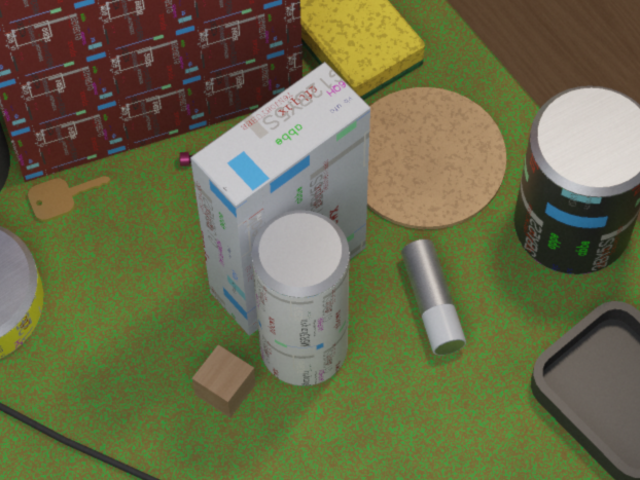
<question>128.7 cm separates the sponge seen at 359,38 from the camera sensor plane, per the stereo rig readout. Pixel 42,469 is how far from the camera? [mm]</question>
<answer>1168 mm</answer>
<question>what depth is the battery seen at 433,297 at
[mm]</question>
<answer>1197 mm</answer>
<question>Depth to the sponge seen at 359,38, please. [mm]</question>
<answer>1287 mm</answer>
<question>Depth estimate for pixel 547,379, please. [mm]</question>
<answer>1190 mm</answer>
